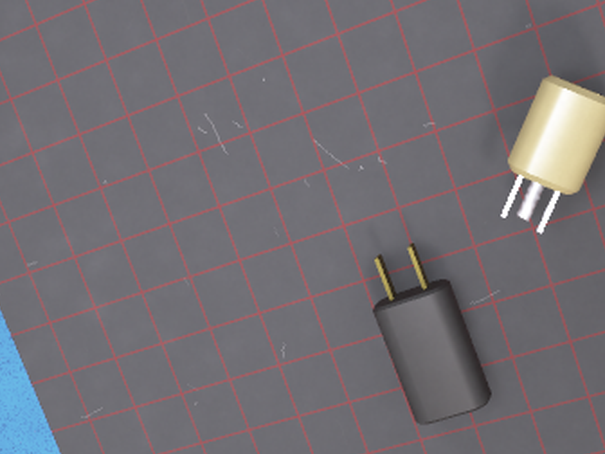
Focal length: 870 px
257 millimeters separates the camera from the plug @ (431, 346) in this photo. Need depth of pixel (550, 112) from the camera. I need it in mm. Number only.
224

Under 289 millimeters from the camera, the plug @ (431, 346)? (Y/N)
Y

